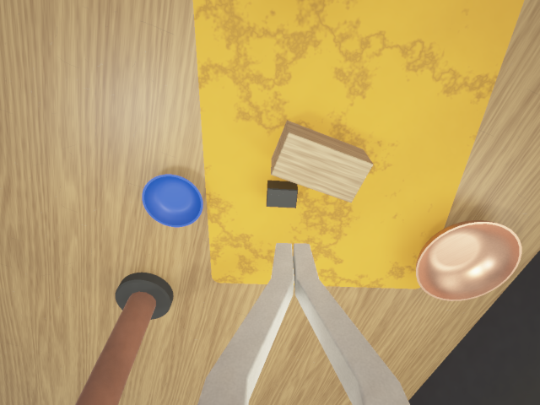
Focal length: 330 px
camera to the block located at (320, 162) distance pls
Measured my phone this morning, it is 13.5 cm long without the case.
Around 37.9 cm.
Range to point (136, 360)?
63.9 cm from the camera.
